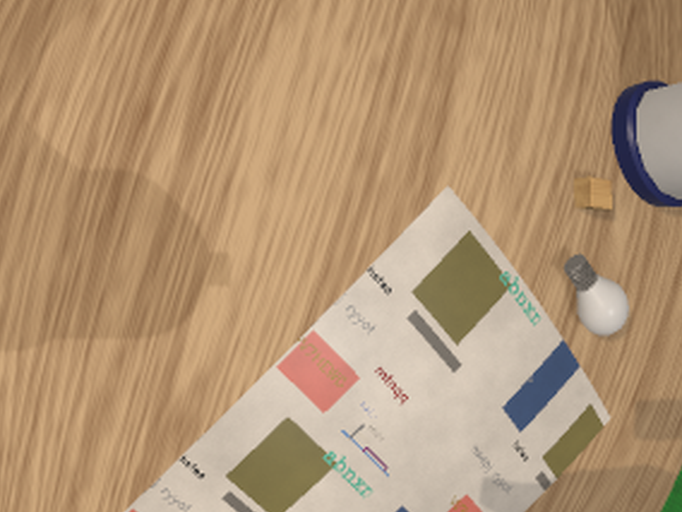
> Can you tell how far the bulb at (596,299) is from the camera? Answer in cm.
31.2
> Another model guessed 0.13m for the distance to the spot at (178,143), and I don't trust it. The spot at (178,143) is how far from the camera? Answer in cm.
28
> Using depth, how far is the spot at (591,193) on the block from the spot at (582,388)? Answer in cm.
13.1
